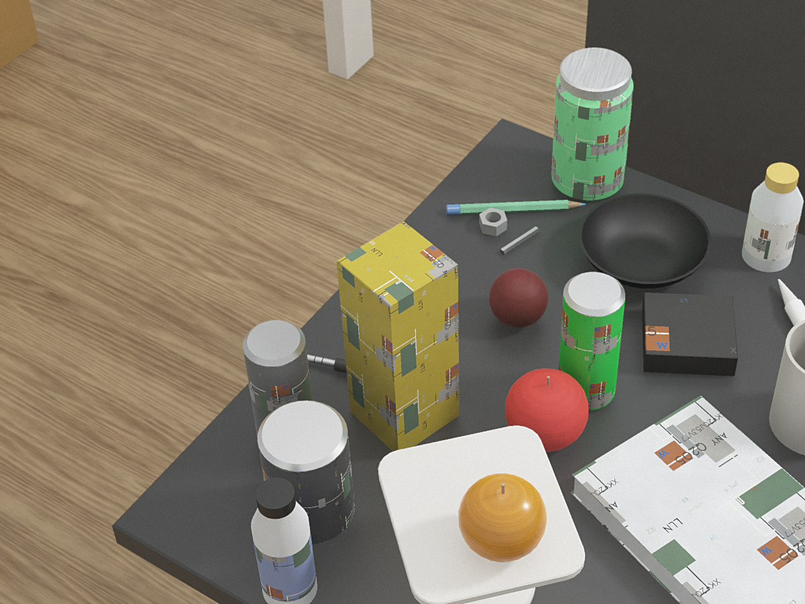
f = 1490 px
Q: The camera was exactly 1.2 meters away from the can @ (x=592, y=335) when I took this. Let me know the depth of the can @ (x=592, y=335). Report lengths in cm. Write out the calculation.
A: Distance = 120.0 cm (from the question)
Answer: 120.0 cm
